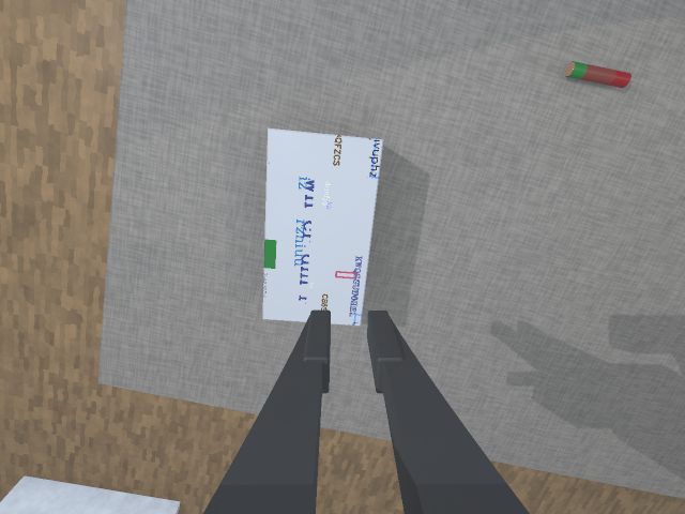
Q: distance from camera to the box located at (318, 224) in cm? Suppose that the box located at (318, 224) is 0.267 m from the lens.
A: The camera is 26.7 cm from the box located at (318, 224).
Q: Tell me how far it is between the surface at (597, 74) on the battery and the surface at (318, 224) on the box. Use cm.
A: 25.4 cm
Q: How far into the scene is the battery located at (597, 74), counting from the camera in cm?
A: 28.8 cm from the camera.
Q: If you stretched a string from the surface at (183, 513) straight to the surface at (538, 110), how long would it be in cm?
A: 197 cm
